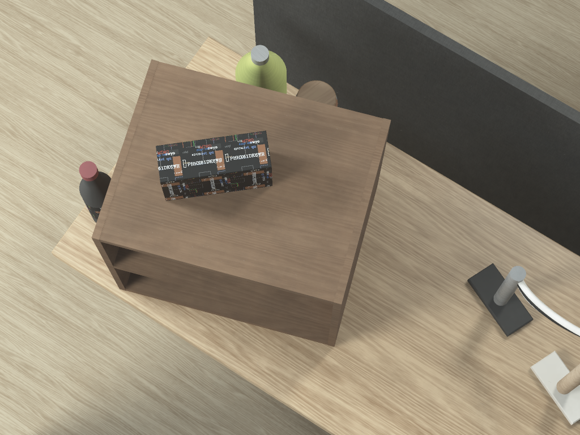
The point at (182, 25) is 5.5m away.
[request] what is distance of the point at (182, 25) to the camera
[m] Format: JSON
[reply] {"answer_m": 5.5}
